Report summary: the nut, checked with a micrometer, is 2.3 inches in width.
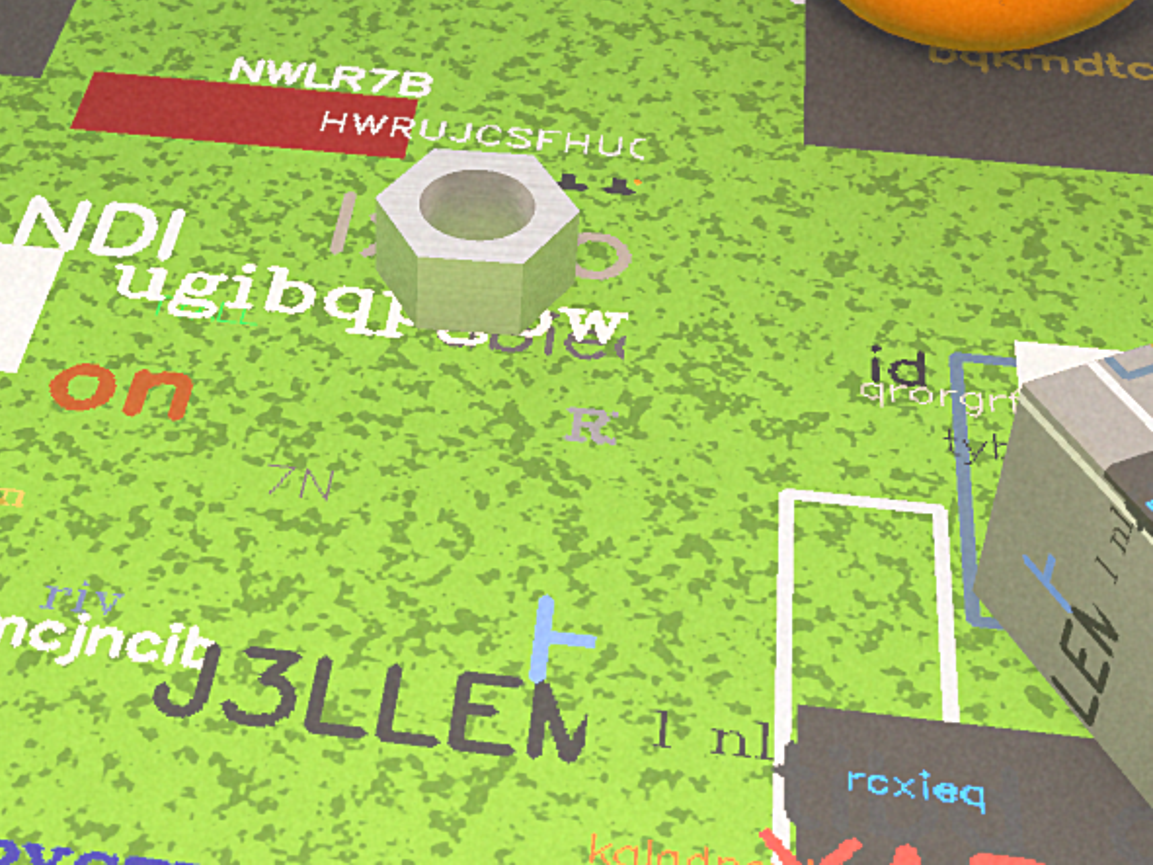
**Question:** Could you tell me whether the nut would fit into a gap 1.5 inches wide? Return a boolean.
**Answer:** False

